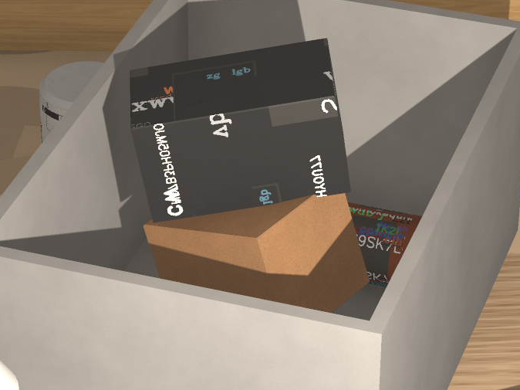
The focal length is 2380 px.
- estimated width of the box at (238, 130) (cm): 13
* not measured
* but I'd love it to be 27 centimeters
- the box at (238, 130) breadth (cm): 13
